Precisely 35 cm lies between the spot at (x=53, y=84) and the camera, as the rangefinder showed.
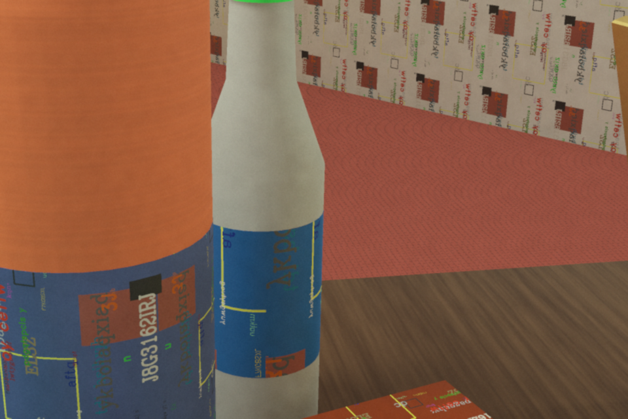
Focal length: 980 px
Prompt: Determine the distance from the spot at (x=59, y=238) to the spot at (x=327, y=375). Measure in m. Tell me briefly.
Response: As the crow flies, the spot at (x=59, y=238) to the spot at (x=327, y=375) is 0.357 metres.

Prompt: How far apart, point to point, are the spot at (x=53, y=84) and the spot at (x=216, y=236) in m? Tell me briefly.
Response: Between the spot at (x=53, y=84) and the spot at (x=216, y=236), the distance is 0.228 metres.

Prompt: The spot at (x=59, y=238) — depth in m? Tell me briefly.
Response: The spot at (x=59, y=238) sits 0.371 metres from the camera.

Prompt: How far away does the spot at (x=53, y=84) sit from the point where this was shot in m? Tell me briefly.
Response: Relative to the camera, the spot at (x=53, y=84) sits at a depth of 0.35 metres.

